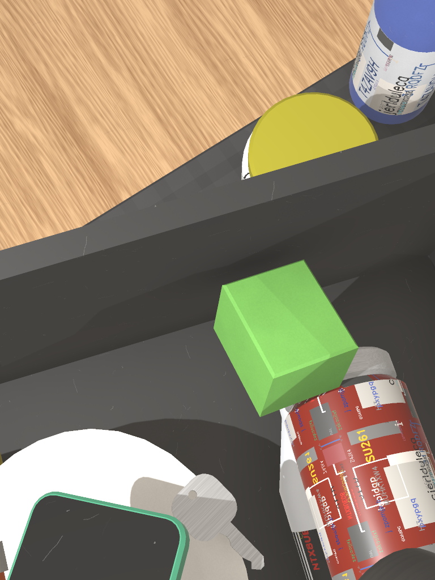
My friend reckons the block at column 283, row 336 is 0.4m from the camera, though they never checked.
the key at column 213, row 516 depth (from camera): 0.371m
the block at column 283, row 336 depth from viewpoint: 0.361m
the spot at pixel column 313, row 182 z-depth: 0.307m
